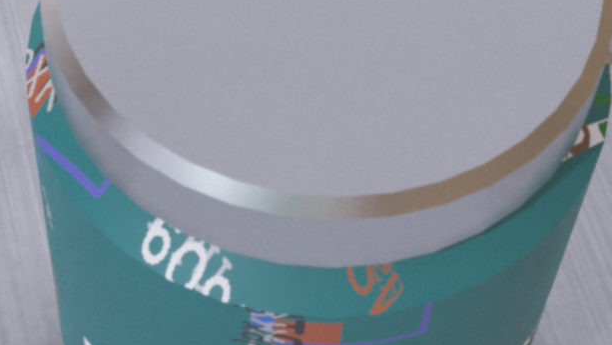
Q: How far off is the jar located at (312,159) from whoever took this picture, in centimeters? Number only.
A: 20.5
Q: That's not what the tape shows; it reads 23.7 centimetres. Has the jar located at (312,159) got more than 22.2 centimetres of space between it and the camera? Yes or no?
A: yes
